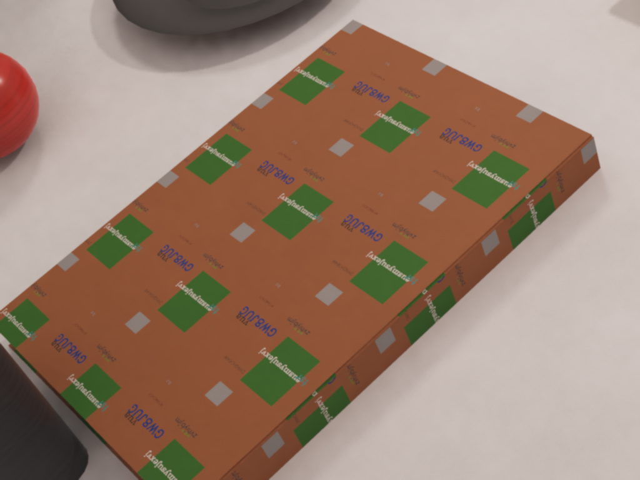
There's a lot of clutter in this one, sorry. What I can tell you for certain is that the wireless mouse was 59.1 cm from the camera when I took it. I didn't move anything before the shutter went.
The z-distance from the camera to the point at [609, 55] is 60.9 cm.
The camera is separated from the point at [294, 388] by 50.9 cm.
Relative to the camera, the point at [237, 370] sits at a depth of 52.4 cm.
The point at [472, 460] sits 48.6 cm from the camera.
